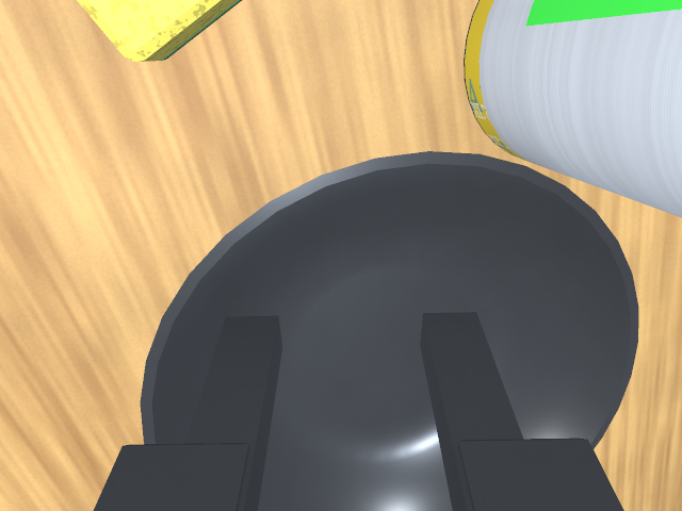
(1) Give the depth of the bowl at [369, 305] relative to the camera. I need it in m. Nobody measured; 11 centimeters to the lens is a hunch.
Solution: 0.161 m
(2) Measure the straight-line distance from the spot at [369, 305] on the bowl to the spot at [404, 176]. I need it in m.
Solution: 0.055 m
